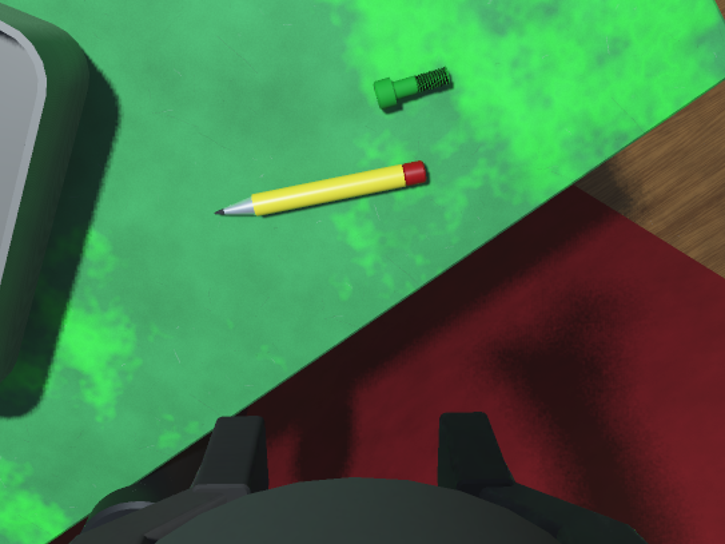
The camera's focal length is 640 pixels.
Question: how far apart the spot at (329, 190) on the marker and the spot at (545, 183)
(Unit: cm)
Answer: about 12.6 centimetres

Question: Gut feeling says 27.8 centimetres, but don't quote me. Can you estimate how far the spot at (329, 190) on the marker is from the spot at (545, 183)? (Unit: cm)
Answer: about 12.6 centimetres

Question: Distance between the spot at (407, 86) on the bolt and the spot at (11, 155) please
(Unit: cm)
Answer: about 22.1 centimetres

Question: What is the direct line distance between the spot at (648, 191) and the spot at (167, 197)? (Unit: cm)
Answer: about 117 centimetres

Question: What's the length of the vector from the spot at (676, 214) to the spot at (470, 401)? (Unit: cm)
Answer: about 79.2 centimetres

